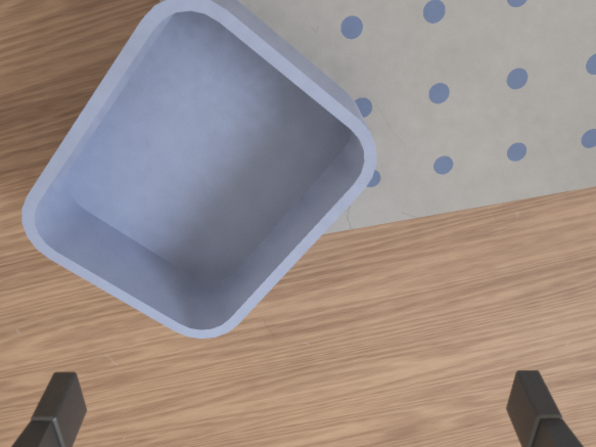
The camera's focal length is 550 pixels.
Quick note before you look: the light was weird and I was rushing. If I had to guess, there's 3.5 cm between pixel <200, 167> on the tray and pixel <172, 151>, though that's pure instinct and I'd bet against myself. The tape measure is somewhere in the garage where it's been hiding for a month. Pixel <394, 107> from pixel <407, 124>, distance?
1 cm.
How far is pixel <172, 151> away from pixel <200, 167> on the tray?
1.5 cm.
